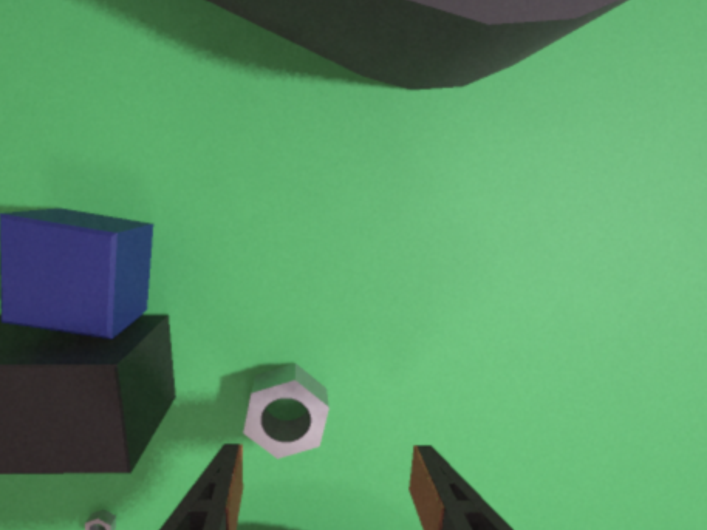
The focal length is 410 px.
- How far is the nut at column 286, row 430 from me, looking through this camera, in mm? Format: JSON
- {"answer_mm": 137}
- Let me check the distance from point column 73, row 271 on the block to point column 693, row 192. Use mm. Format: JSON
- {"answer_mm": 187}
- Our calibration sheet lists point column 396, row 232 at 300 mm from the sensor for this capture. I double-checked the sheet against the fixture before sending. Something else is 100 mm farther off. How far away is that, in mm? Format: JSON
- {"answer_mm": 400}
